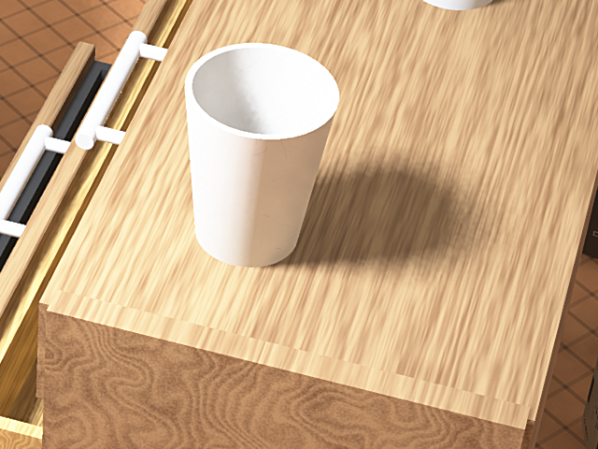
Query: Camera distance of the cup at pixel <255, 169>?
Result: 111.7 cm or so.
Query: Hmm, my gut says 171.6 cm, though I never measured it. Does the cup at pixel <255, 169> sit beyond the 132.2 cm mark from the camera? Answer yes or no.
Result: no
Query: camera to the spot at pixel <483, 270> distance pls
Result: Depth: 118.5 cm.
